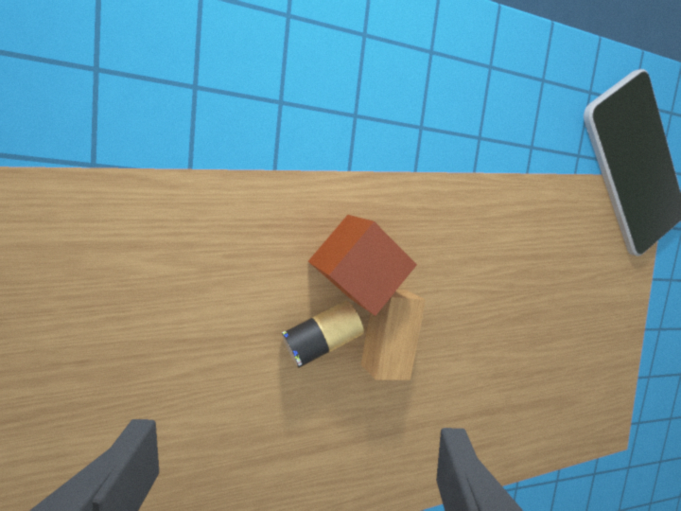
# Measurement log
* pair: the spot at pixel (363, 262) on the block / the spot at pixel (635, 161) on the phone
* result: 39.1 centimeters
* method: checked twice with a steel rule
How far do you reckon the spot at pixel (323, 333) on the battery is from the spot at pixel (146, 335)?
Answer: 15.2 centimeters
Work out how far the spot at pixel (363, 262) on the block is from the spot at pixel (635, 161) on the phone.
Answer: 39.1 centimeters
